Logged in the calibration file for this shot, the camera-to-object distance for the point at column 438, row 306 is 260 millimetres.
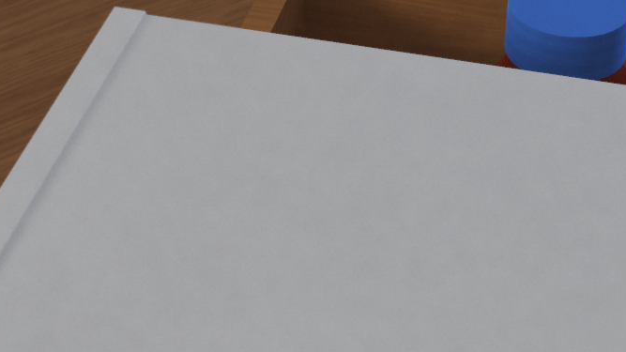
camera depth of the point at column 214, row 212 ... 276 millimetres
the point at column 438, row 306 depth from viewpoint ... 260 millimetres
